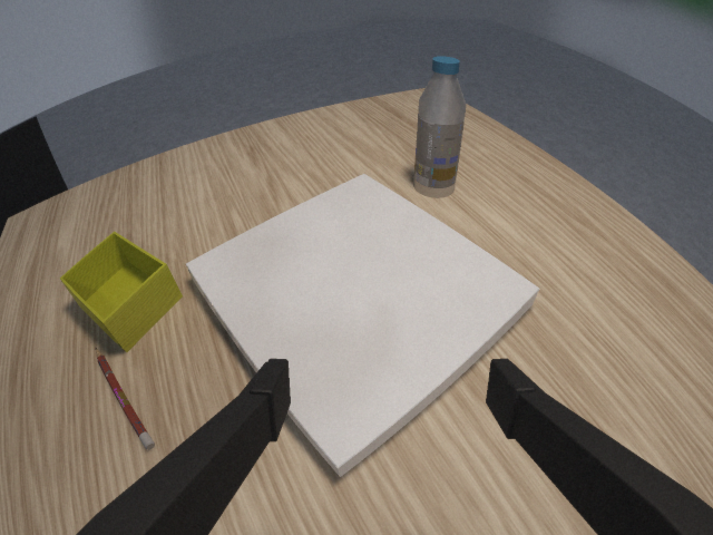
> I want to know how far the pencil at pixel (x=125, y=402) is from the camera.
11.2 in
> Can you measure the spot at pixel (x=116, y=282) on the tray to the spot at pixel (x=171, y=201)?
6.2 in
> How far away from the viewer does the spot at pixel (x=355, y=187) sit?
17.9 in
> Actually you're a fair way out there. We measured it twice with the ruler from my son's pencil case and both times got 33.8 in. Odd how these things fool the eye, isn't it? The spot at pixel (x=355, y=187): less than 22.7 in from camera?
no
